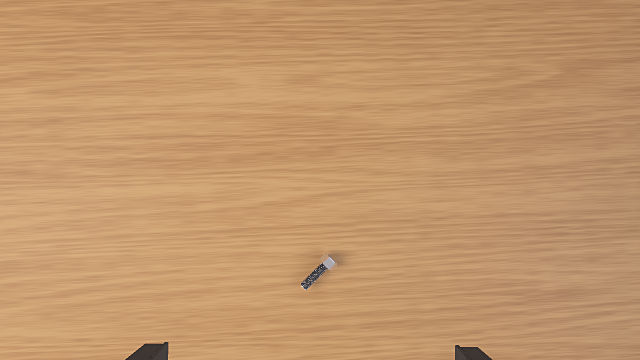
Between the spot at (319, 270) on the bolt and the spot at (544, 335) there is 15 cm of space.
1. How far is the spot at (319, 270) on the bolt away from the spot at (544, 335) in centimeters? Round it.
15 cm
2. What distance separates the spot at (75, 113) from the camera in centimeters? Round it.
The depth is 22 cm.
